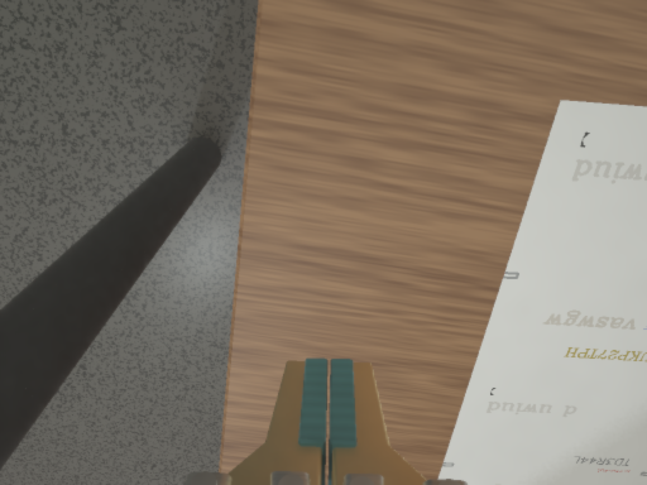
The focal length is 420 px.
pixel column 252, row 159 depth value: 0.176 m.
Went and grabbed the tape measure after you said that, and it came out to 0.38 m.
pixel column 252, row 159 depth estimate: 0.38 m.
